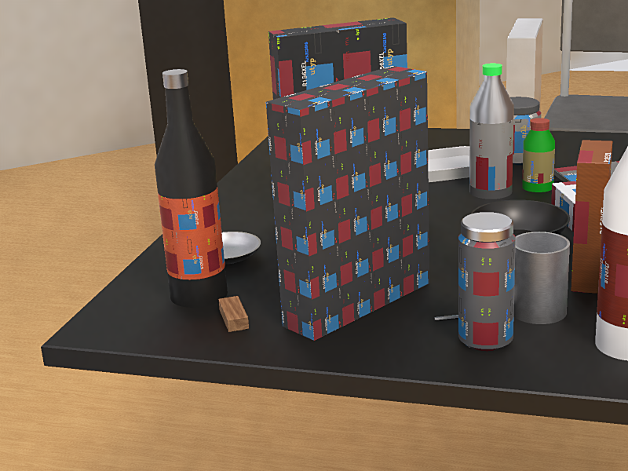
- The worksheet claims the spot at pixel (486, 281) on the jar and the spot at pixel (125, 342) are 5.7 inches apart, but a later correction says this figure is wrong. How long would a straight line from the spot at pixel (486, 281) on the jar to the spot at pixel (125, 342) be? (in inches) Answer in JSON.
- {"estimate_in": 17.4}
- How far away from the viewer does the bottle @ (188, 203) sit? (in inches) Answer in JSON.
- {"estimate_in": 49.1}
